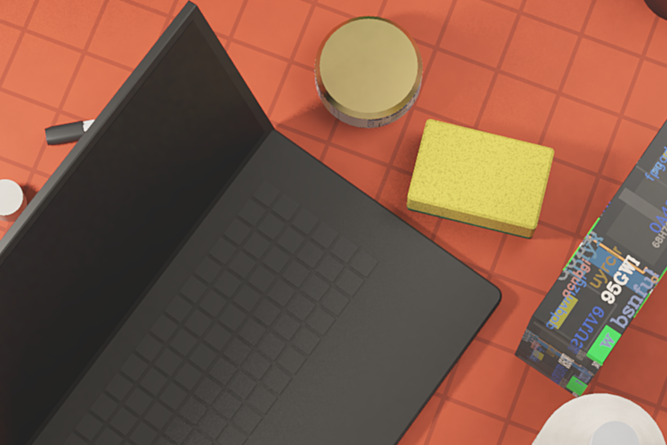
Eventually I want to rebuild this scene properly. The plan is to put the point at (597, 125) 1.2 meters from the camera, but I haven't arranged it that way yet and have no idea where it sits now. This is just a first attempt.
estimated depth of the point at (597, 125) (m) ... 1.8
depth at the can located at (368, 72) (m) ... 1.7
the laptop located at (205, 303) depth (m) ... 1.7
